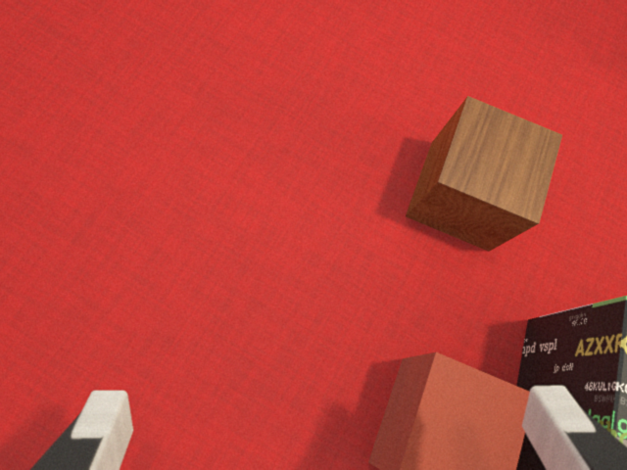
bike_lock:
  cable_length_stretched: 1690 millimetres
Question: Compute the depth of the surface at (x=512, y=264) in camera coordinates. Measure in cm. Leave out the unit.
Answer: 22.5

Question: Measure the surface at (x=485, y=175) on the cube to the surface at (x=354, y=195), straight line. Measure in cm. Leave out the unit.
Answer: 5.7

